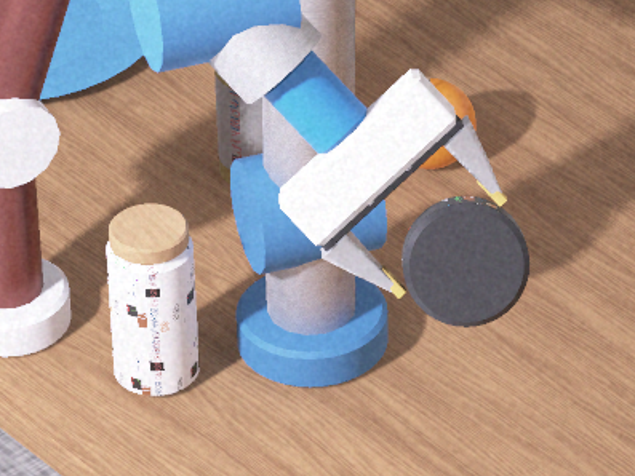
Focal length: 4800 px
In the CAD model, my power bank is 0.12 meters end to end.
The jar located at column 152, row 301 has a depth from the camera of 3.57 meters.
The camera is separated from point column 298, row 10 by 3.17 meters.
